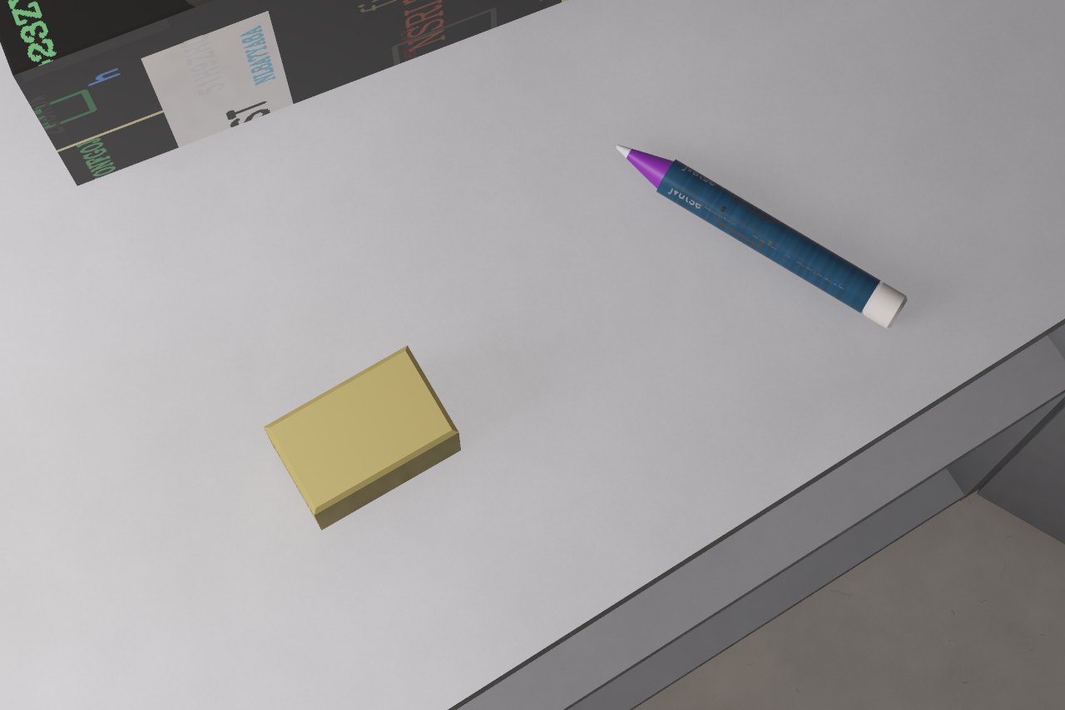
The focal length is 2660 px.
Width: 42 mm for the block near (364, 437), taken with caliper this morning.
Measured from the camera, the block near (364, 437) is 672 mm away.
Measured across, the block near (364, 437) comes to 42 mm.
